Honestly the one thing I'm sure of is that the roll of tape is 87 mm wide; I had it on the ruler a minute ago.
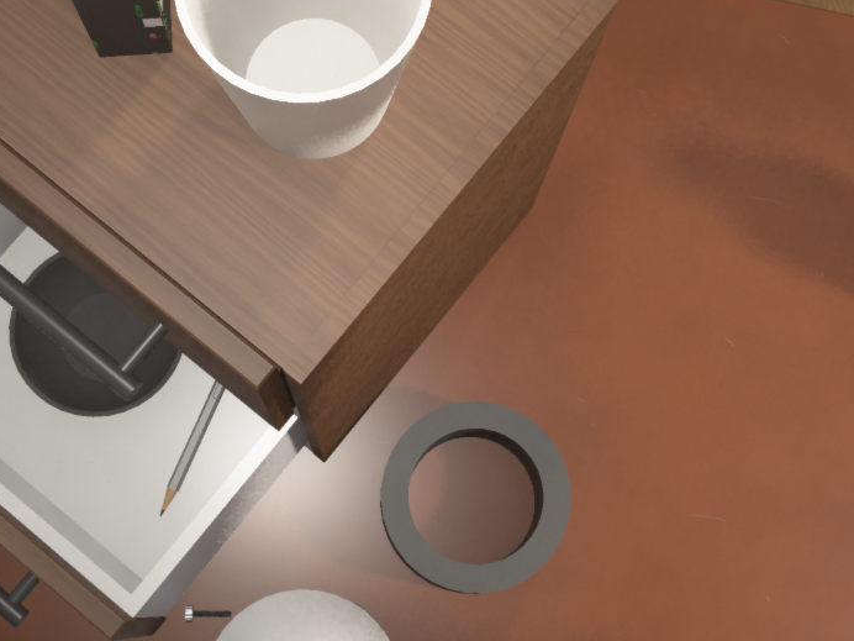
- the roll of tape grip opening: 87 mm
